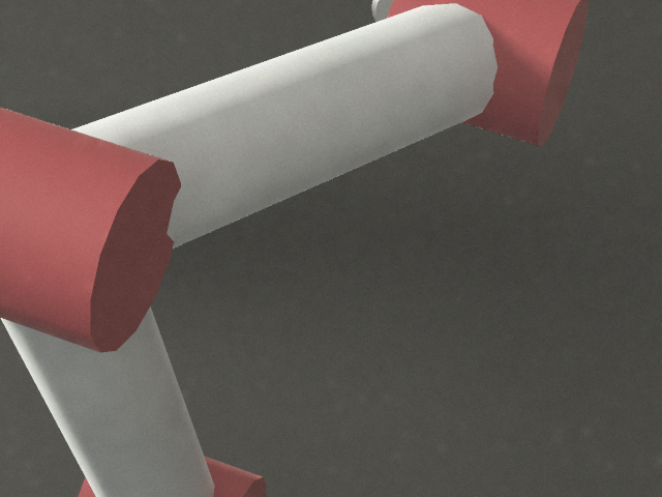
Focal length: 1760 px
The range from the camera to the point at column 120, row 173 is 17.2 inches.
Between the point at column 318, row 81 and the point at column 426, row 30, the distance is 2.2 inches.
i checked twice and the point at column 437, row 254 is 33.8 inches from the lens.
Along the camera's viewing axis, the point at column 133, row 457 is 21.8 inches out.
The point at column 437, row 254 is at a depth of 33.8 inches.
